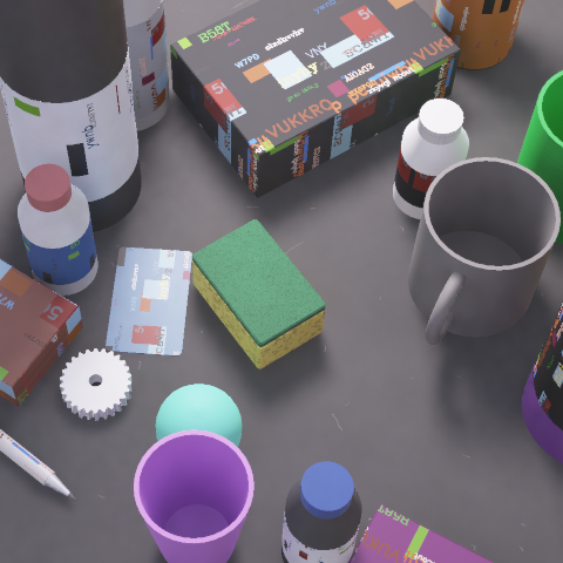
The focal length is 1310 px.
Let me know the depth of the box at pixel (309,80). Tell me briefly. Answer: 97 cm from the camera.
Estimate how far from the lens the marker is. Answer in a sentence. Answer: It's roughly 87.6 cm from the lens.
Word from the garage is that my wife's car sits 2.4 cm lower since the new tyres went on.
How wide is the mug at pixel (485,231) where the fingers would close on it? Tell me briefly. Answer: Just about 8.6 cm.
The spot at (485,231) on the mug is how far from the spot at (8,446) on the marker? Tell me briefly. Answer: 37.5 cm or so.
